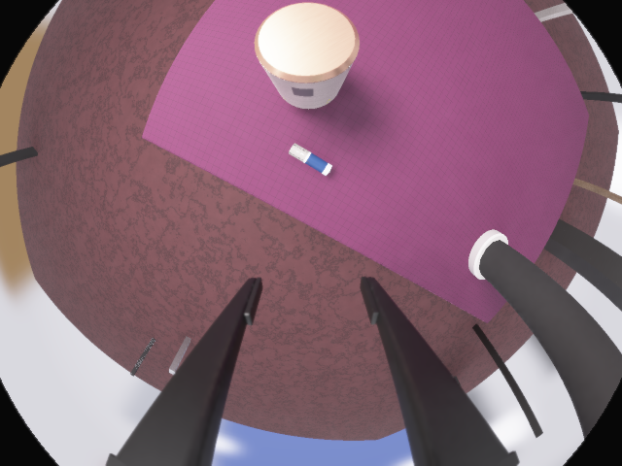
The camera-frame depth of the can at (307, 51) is 10.6 cm.
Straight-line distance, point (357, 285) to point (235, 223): 85.4 cm.
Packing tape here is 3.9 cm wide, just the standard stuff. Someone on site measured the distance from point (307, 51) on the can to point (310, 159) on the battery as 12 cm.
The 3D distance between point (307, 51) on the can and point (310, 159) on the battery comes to 12 cm.
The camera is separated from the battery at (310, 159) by 21.4 cm.
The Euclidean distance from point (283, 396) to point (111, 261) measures 224.2 cm.
